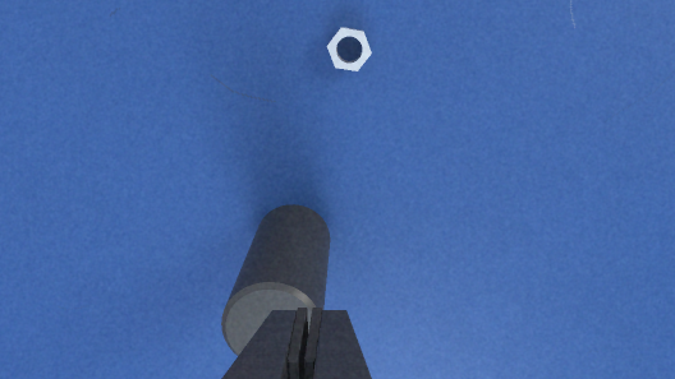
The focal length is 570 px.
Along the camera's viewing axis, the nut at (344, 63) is 7.3 in out.
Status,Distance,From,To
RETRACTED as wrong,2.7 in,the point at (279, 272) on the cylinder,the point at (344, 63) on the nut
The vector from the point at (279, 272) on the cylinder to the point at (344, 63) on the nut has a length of 2.9 in.
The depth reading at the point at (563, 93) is 7.6 in.
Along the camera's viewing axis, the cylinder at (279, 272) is 6.1 in out.
